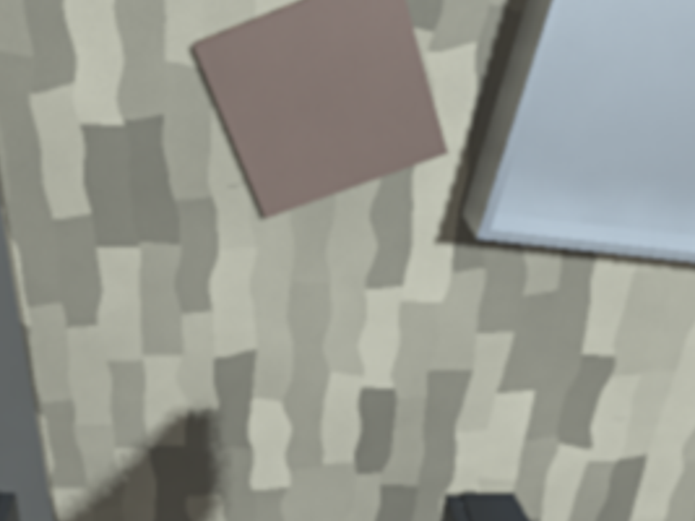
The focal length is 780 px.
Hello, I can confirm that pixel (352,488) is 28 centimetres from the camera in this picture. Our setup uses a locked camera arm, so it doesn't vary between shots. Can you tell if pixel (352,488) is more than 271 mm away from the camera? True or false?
true
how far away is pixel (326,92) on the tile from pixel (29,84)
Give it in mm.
77
